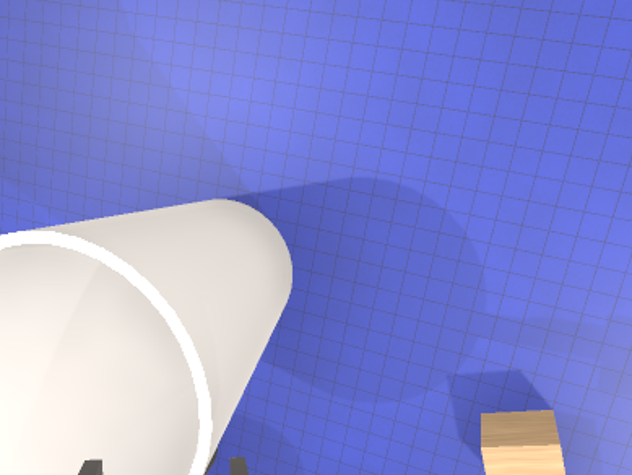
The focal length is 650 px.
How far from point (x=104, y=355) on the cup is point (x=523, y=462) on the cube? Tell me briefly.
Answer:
Estimated: 14.5 cm.
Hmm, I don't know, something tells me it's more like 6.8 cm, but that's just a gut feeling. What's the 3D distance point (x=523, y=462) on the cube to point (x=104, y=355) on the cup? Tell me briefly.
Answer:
About 14.5 cm, straight-line.
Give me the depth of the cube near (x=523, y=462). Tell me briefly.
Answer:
Maybe 22.5 cm.
